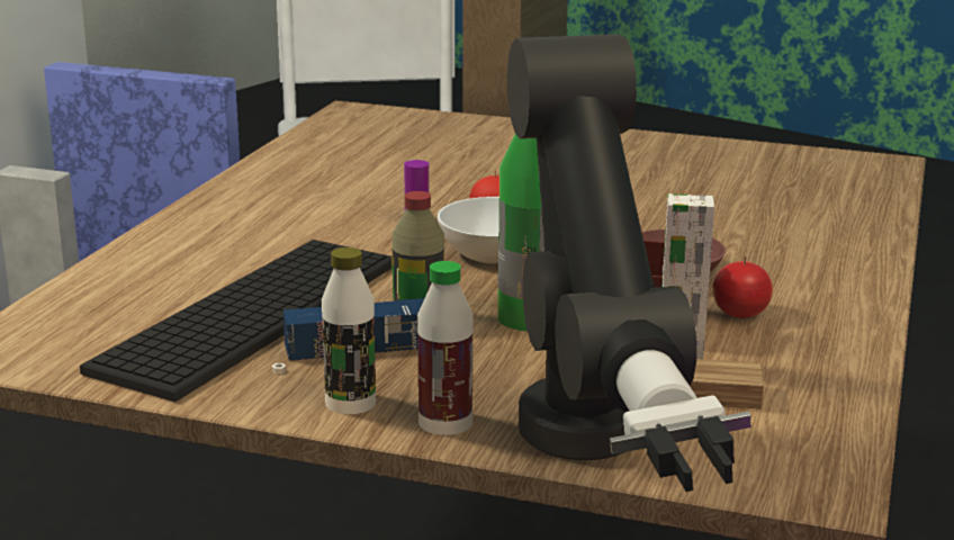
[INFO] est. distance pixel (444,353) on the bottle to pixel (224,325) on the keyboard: 34cm
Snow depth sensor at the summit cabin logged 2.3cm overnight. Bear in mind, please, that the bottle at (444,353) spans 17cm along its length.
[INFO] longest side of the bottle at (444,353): 17cm
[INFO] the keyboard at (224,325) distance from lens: 155cm
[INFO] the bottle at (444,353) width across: 5cm
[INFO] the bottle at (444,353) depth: 133cm
